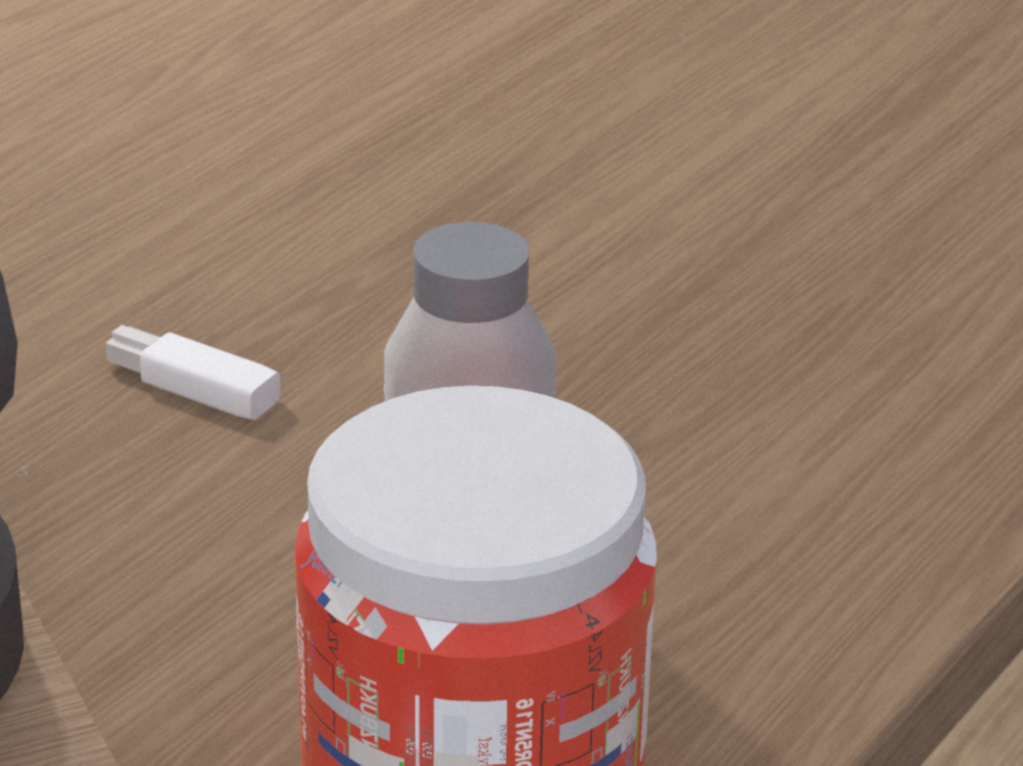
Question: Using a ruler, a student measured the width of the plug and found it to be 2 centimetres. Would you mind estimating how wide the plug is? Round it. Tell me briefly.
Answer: 2 centimetres

